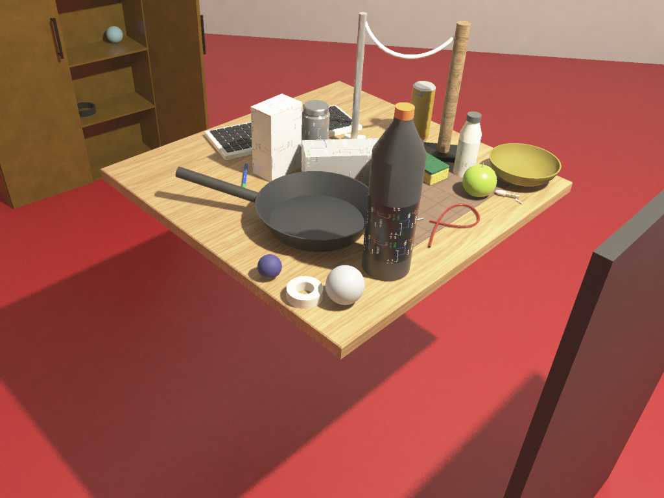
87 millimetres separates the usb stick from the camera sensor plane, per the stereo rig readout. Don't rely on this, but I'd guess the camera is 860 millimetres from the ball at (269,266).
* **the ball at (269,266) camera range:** 1106 millimetres
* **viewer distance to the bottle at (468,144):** 1386 millimetres
